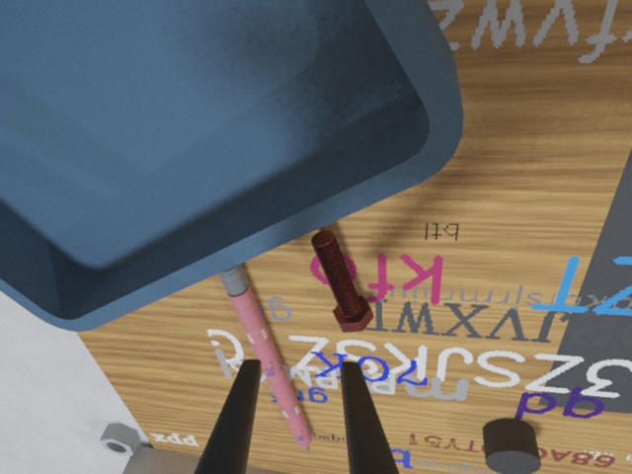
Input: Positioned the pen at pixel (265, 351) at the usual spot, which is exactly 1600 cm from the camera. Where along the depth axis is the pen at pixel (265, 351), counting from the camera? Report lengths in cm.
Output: It looks closer to 18.7 cm, so I'd double-check that 1600 cm.
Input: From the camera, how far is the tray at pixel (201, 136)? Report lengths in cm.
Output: 13.3 cm
